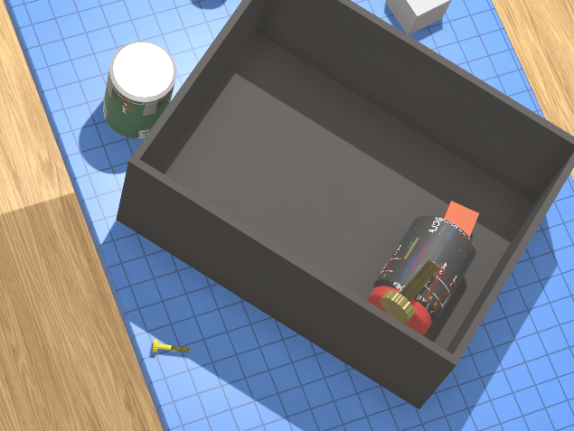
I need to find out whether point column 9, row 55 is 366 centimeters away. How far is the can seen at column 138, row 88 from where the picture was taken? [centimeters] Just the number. 210
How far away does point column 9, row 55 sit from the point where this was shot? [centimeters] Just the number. 300
